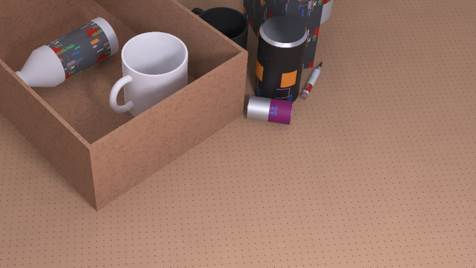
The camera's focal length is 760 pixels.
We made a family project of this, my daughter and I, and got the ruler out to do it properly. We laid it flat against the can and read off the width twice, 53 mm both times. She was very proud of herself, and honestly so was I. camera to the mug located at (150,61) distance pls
921 mm.

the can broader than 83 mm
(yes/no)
No.

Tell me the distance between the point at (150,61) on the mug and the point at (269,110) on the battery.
157 mm.

